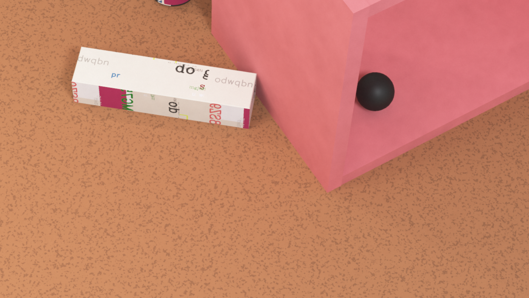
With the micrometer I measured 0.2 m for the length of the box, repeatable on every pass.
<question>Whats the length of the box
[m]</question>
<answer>0.2 m</answer>
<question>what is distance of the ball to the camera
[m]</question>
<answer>approximately 1.6 m</answer>
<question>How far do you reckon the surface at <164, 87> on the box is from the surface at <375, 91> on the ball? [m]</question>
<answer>approximately 0.2 m</answer>
